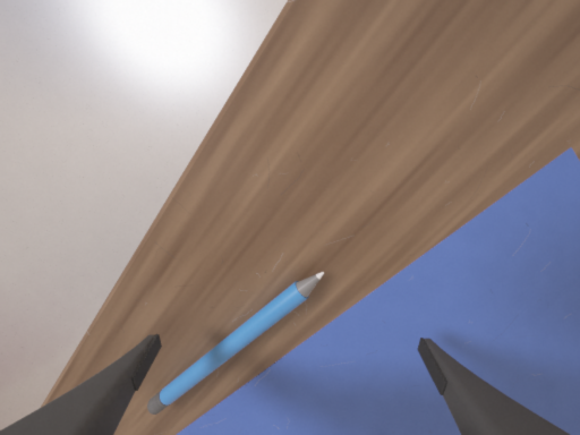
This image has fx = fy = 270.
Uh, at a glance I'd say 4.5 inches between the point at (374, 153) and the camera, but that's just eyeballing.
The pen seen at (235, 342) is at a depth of 4.9 inches.
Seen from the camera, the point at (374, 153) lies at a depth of 3.9 inches.
